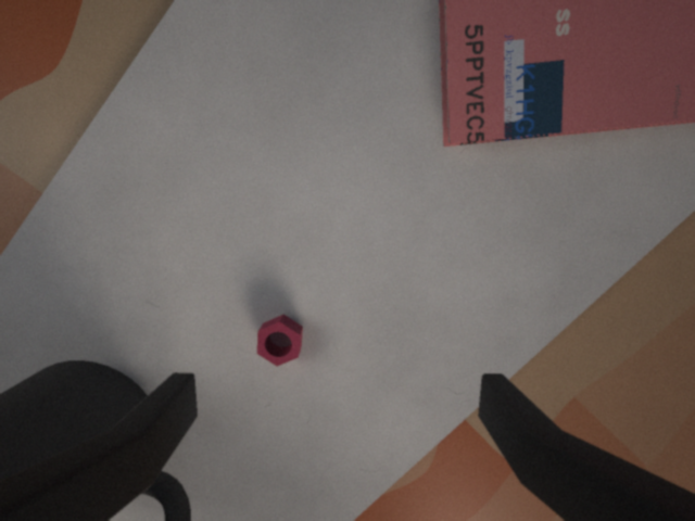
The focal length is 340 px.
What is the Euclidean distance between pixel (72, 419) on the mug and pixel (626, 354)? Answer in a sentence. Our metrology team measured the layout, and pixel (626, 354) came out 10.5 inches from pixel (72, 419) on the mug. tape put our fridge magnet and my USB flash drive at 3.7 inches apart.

The 3D distance between pixel (72, 419) on the mug and pixel (626, 354) comes to 10.5 inches.

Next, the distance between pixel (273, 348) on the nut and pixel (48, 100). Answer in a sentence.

A straight line from pixel (273, 348) on the nut to pixel (48, 100) would be 6.1 inches long.

